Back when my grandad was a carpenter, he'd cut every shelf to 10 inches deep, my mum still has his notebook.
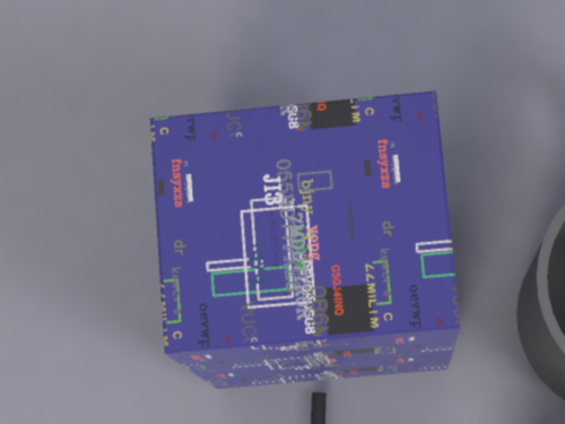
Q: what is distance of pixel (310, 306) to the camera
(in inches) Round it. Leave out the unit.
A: 16
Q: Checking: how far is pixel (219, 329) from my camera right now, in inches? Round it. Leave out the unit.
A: 16
